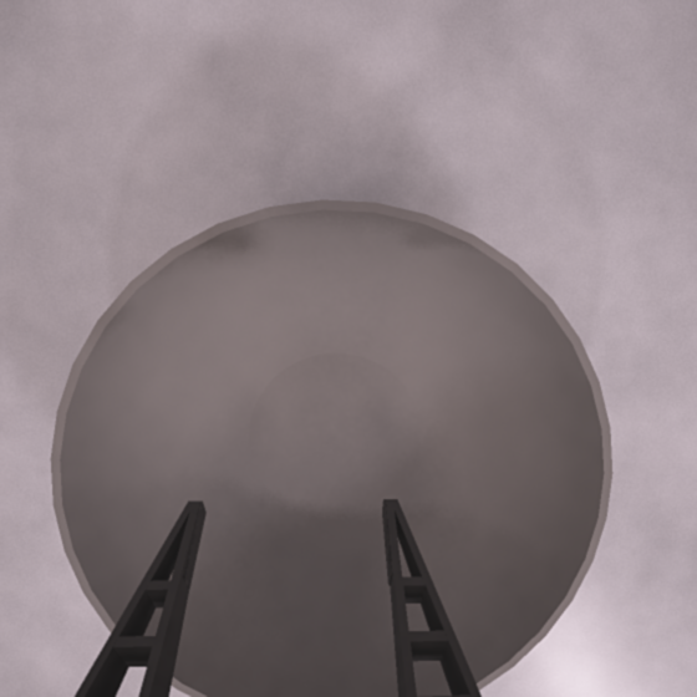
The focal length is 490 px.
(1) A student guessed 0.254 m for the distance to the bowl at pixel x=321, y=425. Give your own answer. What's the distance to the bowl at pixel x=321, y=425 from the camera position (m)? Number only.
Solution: 0.214
